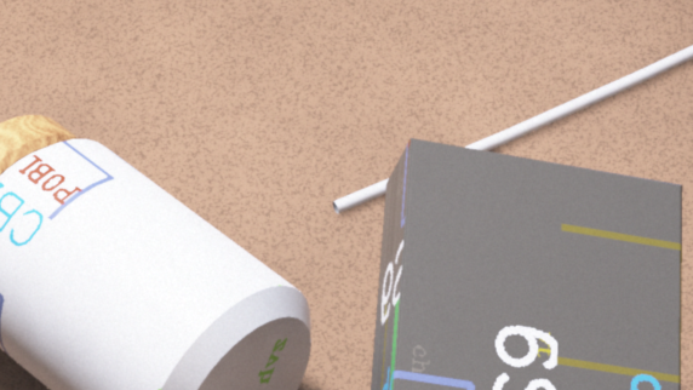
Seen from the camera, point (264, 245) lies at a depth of 67.8 cm.
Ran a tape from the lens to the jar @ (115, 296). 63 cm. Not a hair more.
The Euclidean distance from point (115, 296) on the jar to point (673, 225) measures 15.6 cm.
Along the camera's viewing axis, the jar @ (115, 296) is 63 cm out.
